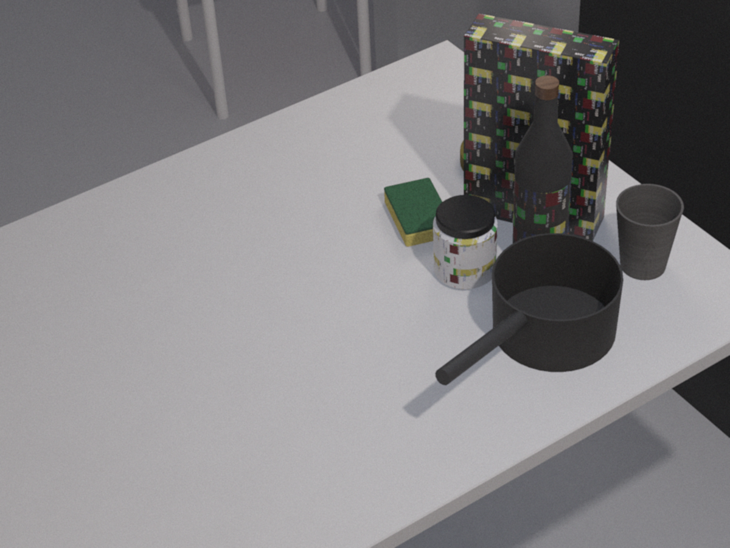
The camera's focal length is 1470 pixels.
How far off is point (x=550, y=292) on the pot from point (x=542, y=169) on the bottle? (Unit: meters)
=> 0.19 m
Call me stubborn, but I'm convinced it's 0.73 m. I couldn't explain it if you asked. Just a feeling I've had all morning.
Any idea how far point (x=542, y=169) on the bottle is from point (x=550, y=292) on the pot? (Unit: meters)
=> 0.19 m
